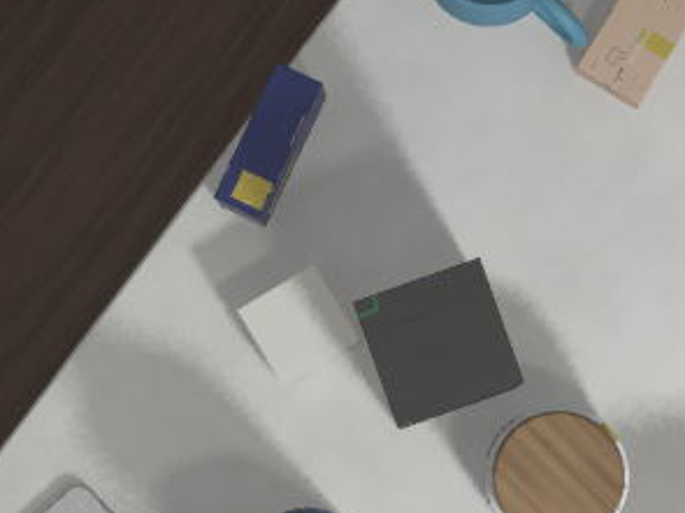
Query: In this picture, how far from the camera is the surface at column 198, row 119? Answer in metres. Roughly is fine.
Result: 2.8 m
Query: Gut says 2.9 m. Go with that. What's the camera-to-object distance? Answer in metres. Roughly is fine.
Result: 2.8 m
